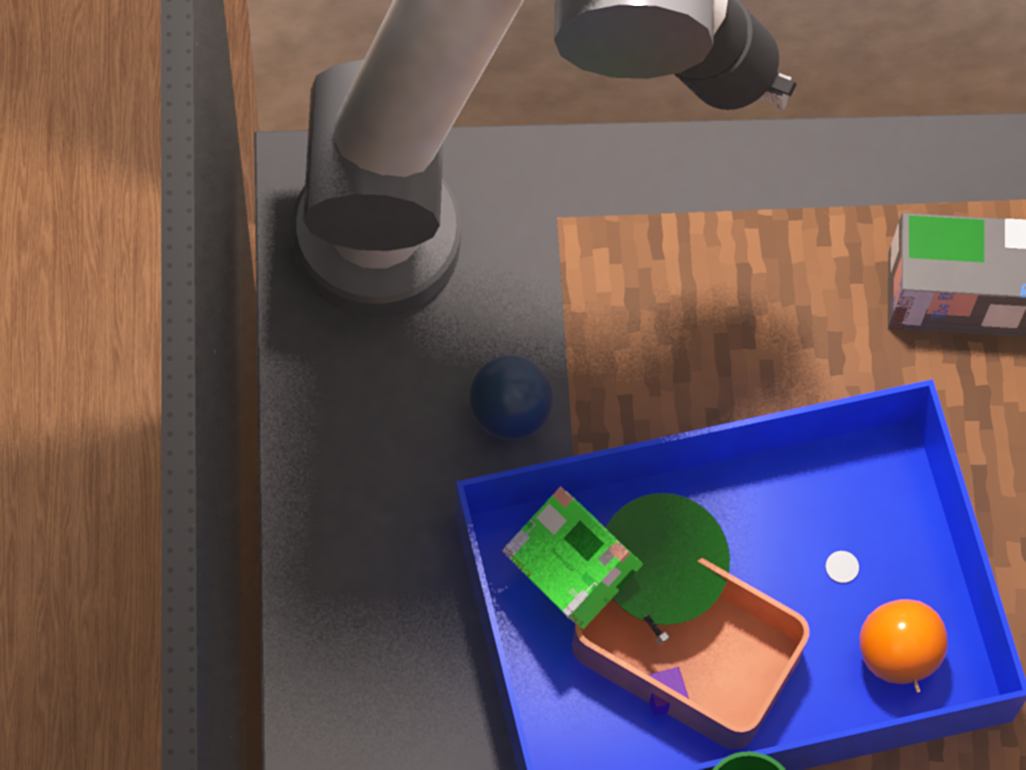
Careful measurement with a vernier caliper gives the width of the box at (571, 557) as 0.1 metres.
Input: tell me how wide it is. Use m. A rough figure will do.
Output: 0.1 metres
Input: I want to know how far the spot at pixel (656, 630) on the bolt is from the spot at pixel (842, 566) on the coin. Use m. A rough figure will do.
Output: 0.2 metres
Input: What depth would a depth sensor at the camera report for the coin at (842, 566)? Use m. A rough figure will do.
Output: 2.8 metres
